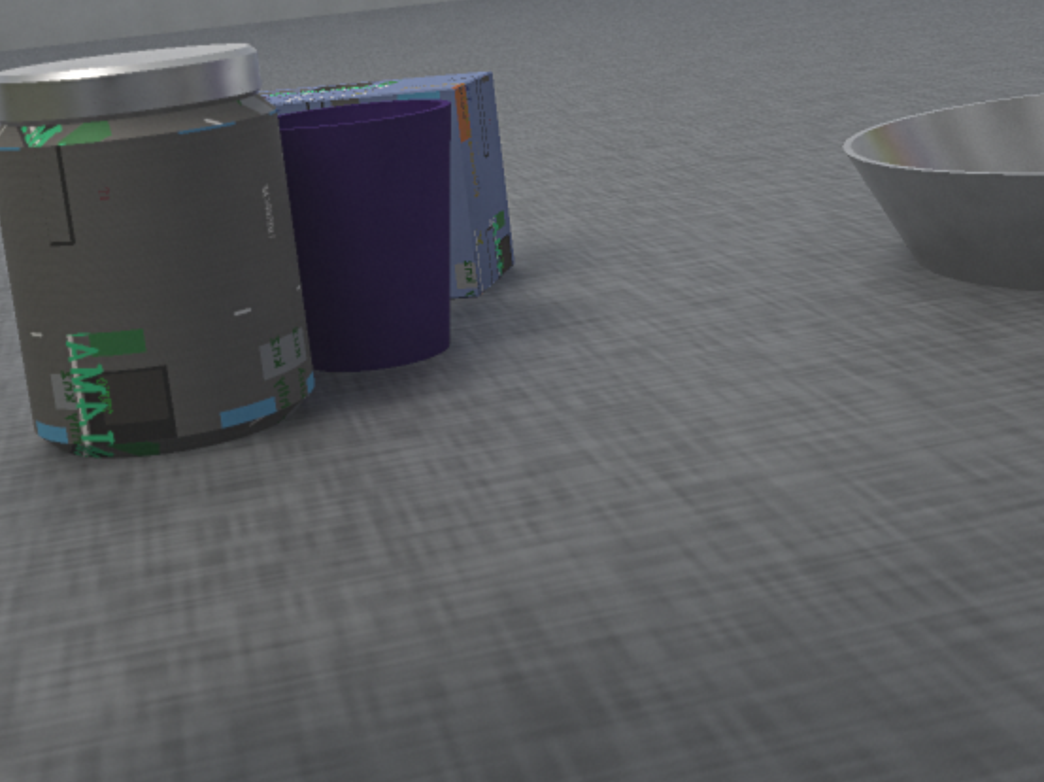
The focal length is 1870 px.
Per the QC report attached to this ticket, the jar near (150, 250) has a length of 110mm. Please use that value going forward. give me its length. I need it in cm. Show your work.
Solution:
Real size = 11.0 cm (as stated)
There's nothing to calculate: the length is 11.0 cm.
